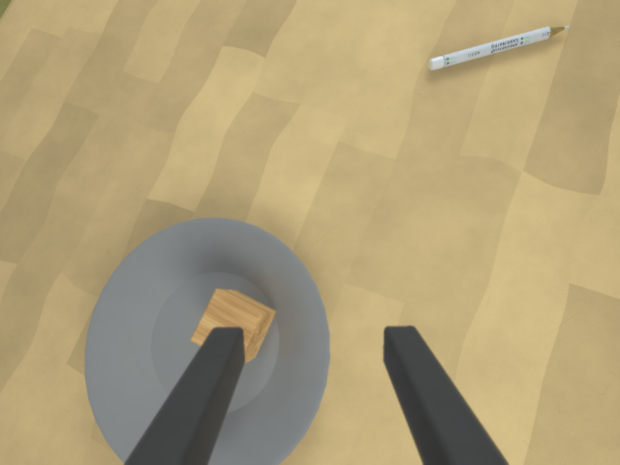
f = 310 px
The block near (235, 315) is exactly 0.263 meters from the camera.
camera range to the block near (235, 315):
0.263 meters
